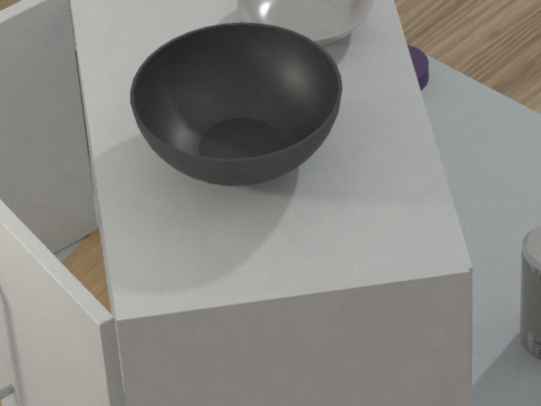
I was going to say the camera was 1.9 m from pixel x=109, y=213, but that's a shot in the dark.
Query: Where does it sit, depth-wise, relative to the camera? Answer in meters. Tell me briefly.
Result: Pixel x=109, y=213 sits 2.1 m from the camera.
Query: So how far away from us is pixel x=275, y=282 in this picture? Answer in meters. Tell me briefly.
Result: Relative to the camera, pixel x=275, y=282 sits at a depth of 2.04 m.
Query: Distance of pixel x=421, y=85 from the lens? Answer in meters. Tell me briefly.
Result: Pixel x=421, y=85 has a depth from the camera of 2.65 m.
